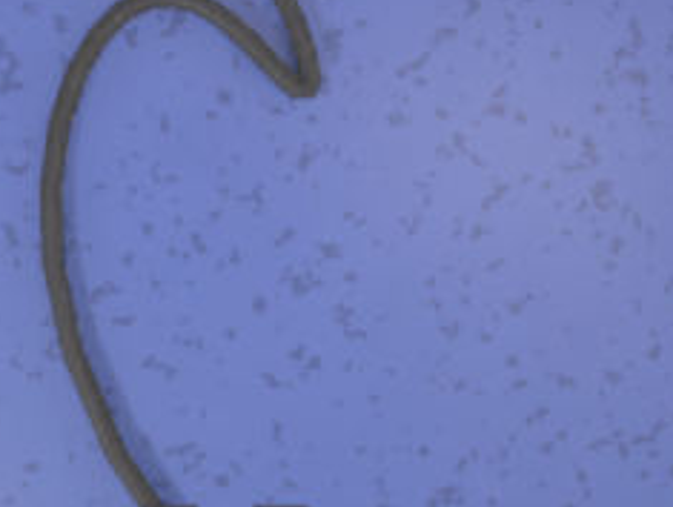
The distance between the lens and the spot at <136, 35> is 207mm.
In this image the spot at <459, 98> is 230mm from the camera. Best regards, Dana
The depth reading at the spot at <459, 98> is 230mm.
